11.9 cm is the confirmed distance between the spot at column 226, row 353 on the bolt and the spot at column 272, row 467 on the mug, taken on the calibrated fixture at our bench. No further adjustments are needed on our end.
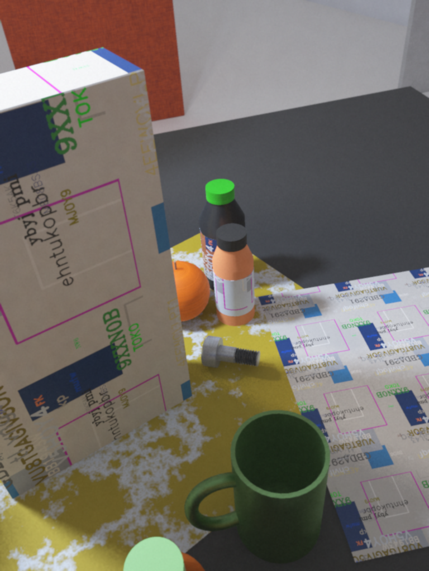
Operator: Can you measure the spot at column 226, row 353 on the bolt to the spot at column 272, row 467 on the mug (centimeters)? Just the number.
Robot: 11.9
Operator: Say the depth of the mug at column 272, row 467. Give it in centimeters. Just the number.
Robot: 38.9
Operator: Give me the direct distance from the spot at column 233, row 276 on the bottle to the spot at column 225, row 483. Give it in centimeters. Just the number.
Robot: 20.7
